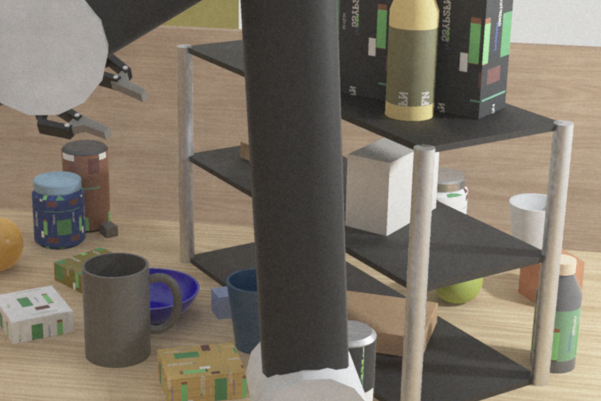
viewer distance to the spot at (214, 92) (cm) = 200.4
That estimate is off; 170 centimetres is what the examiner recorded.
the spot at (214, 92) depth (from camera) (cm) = 170
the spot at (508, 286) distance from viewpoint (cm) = 134.8
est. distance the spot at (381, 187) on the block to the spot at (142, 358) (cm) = 28.1
